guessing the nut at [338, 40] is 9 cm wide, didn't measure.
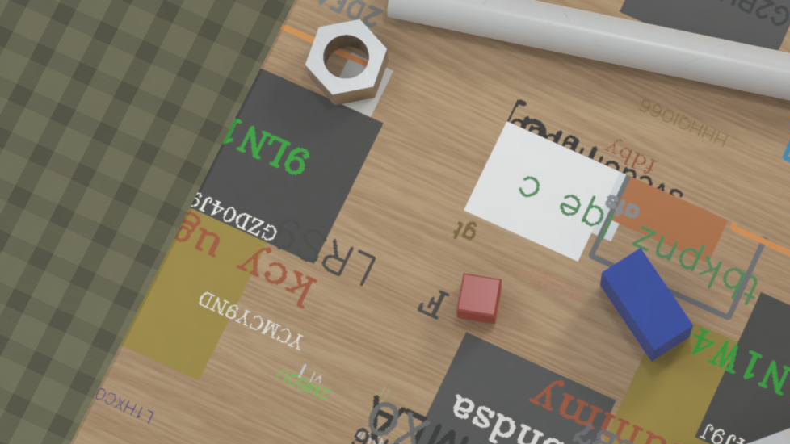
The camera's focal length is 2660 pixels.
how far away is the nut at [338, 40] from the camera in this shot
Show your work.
Real size ≈ 4.4 cm
Edge pixels: (307, 70), (387, 54)
Apparent size = sqrt((387 - 307)^2 + (70 - 54)^2) = 82 px
Depth = focal length * real size / apparent size = 2660 * 4.4 / 82 = 142.7 cm
